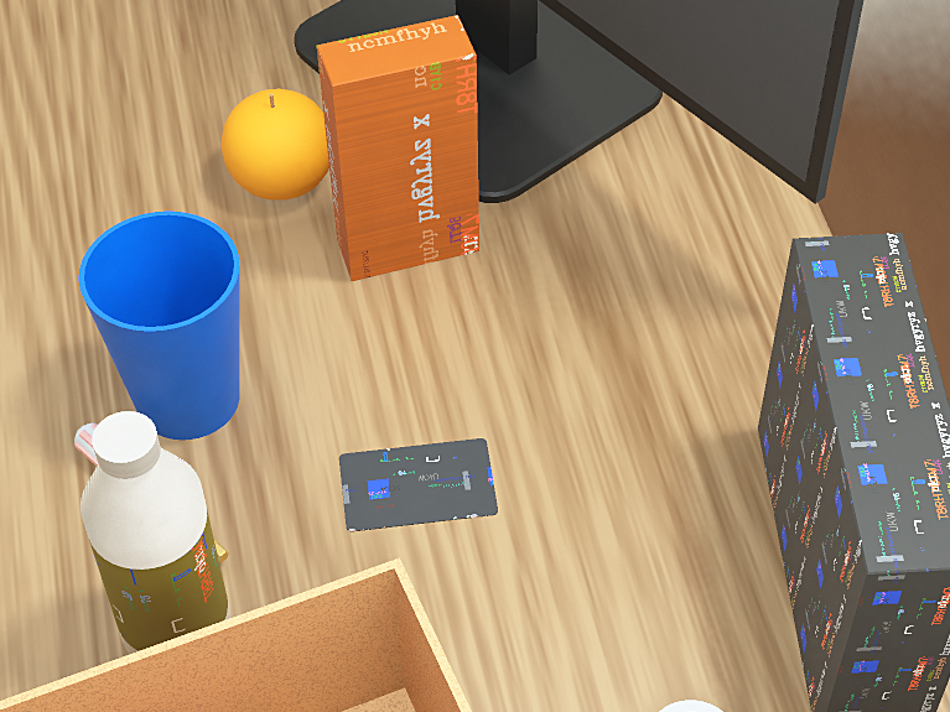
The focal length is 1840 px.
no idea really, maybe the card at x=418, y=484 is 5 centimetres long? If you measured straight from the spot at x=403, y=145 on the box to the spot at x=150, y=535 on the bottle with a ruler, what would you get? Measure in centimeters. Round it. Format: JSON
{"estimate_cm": 30}
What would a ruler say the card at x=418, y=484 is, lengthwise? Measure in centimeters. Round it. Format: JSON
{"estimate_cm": 9}
